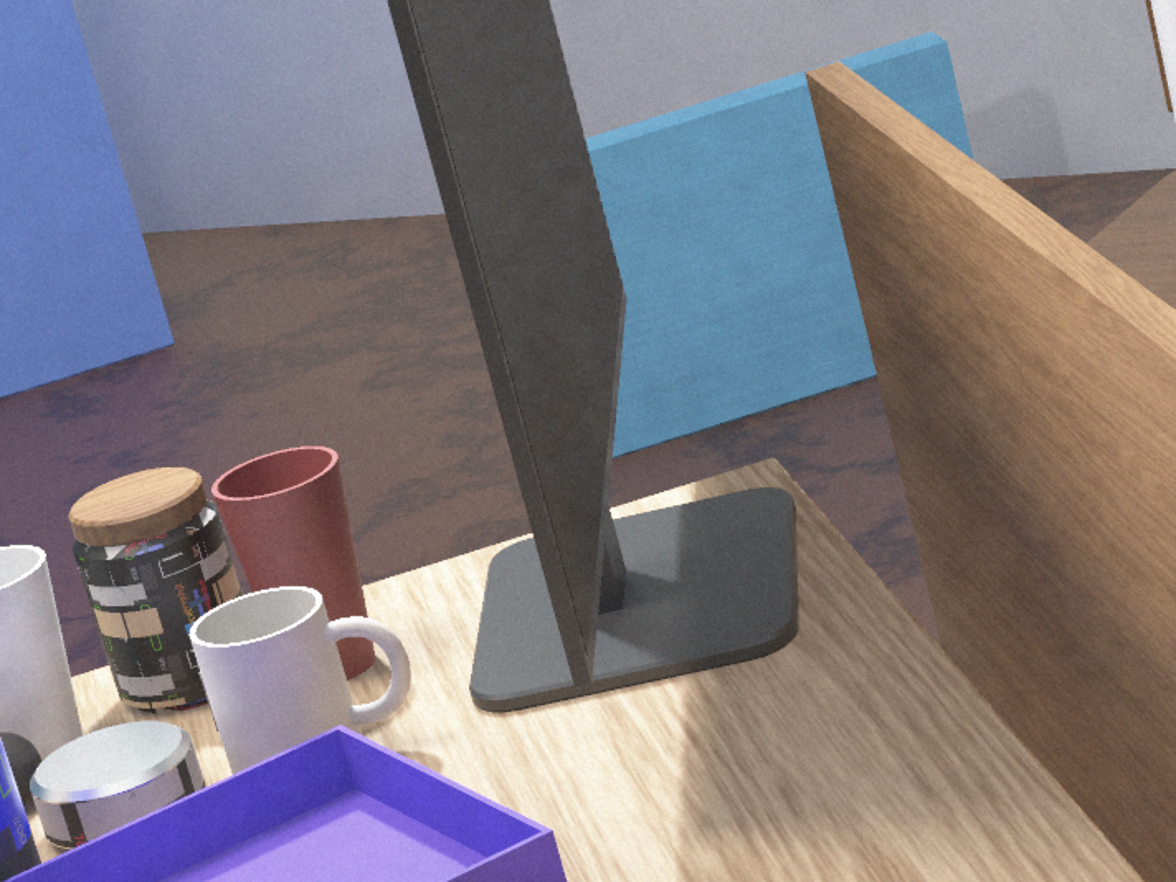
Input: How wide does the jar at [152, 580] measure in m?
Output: about 0.08m
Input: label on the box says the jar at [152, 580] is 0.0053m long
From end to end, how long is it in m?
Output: About 0.13m, going by the photo. Is 0.0053m a typo?
